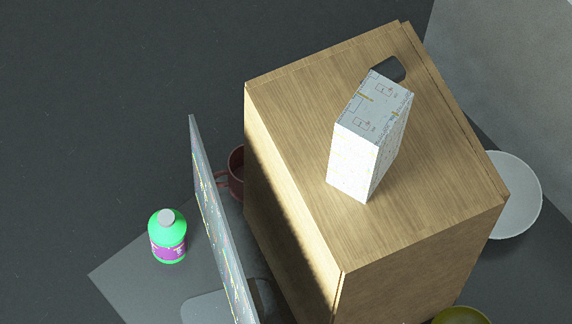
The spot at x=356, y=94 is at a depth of 1.66 meters.
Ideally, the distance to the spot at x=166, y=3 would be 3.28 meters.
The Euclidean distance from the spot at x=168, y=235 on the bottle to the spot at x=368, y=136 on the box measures 0.66 meters.
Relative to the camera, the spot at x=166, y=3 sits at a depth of 3.55 meters.
